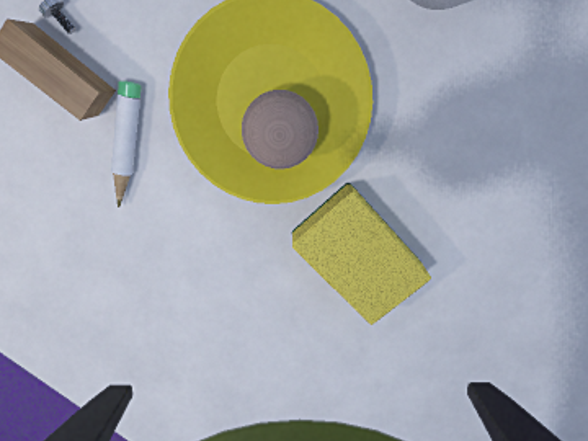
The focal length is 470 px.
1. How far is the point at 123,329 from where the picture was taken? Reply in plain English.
48.5 cm.
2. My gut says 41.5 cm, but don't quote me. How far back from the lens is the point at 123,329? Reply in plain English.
It's about 48.5 cm away.
